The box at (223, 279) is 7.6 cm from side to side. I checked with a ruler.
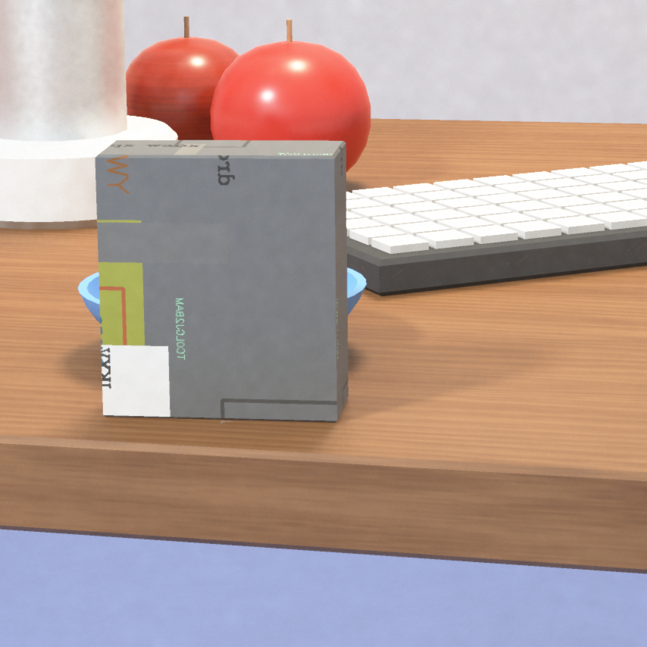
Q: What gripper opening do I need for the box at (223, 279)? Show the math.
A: Real span = 7.6 cm, as given
Answer: 7.6 cm
